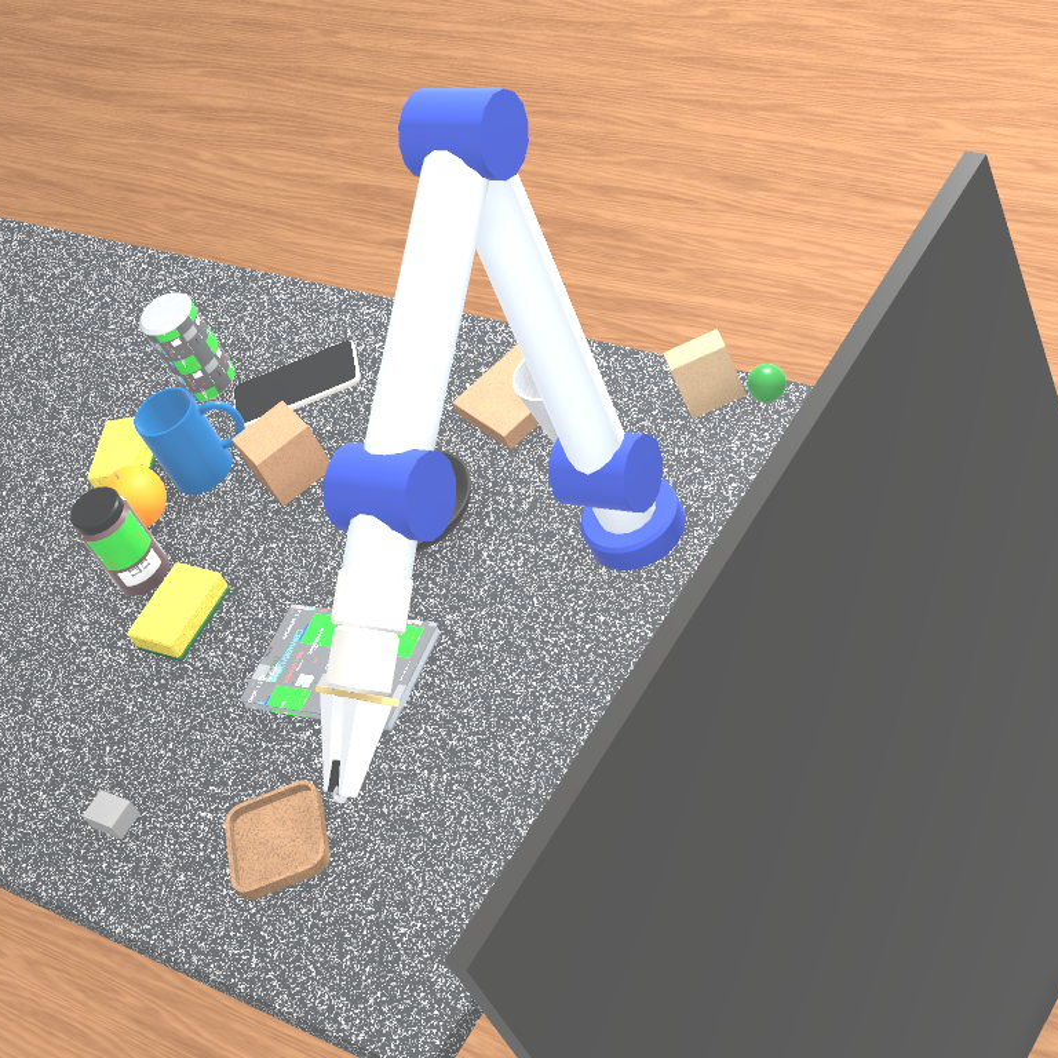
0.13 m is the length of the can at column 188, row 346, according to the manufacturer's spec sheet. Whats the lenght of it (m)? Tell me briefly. The span of the can at column 188, row 346 along its longest direction is 0.13 m.
